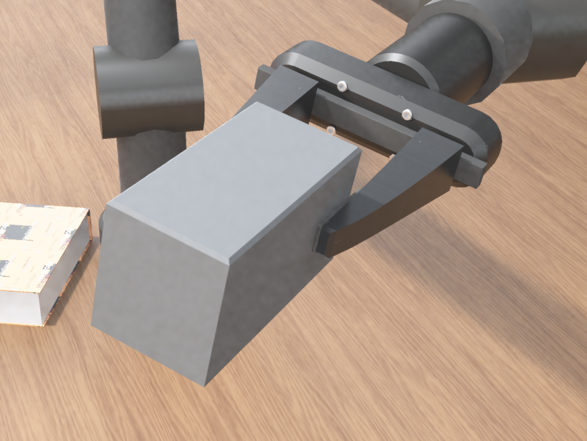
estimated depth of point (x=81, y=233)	101.5 cm.
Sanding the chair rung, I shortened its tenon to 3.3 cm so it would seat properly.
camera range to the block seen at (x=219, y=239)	37.9 cm.
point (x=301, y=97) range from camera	51.3 cm.
